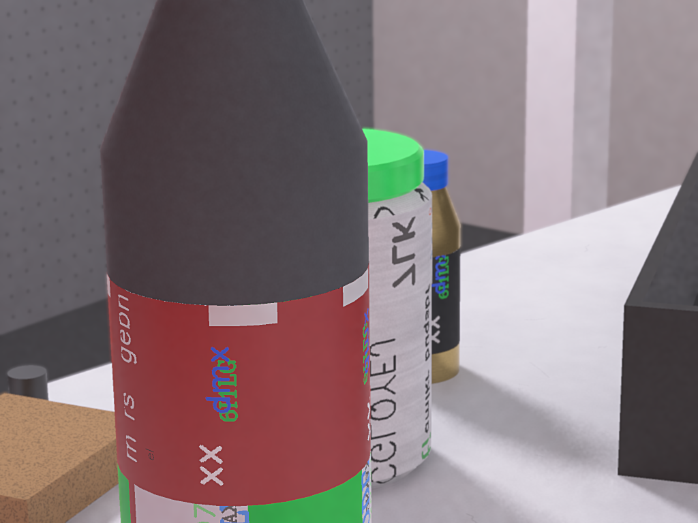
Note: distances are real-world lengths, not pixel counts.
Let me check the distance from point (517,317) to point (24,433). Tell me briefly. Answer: Roughly 30.1 cm in a straight line.
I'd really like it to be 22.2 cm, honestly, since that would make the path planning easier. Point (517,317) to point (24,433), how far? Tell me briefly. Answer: ~30.1 cm
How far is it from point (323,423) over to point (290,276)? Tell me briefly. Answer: The distance is about 4.6 cm.
